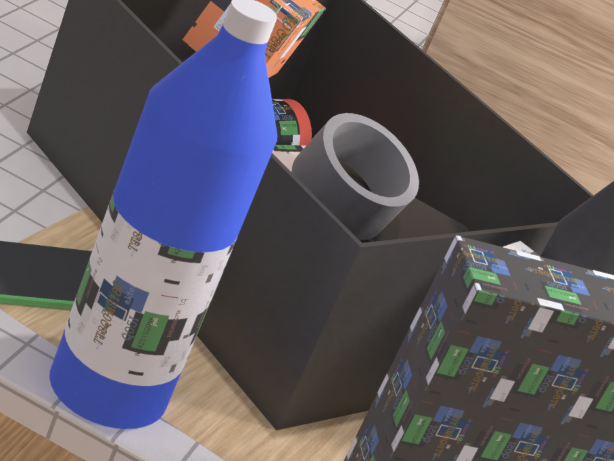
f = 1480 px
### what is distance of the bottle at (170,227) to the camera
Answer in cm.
Looks like 95cm.

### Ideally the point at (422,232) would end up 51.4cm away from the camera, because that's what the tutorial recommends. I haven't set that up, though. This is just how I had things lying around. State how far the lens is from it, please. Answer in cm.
The depth is 125cm.

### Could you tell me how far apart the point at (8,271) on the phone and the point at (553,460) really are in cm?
The distance is about 43.1cm.

